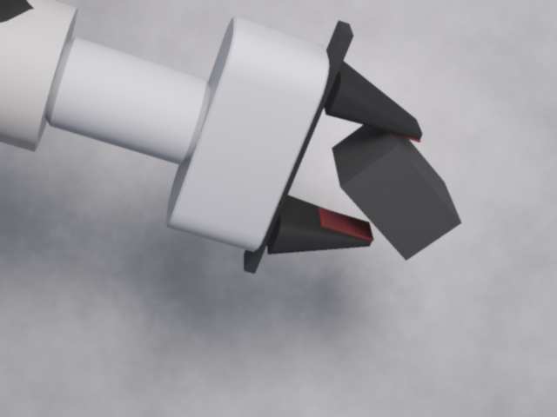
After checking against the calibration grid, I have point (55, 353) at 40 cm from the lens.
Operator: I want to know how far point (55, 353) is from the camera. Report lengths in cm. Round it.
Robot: 40 cm
